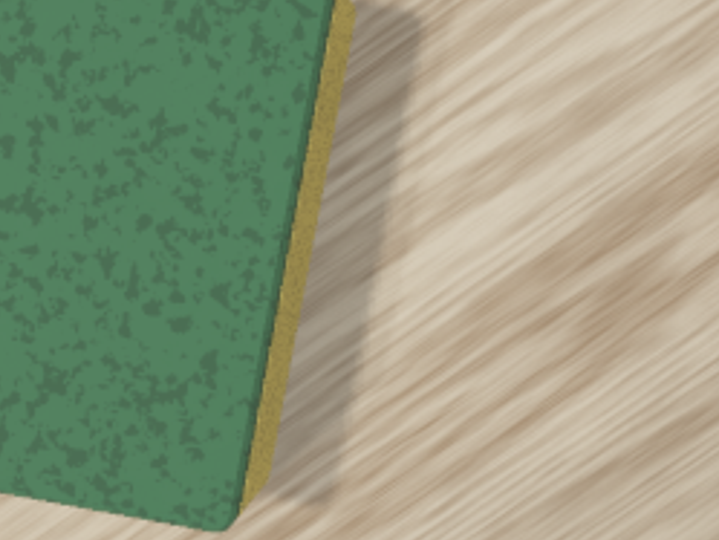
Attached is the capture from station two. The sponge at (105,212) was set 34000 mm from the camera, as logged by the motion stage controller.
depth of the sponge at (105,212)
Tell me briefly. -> 34000 mm can't be right. It looks like about 218 mm.
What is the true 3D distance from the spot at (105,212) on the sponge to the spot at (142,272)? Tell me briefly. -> approx 12 mm
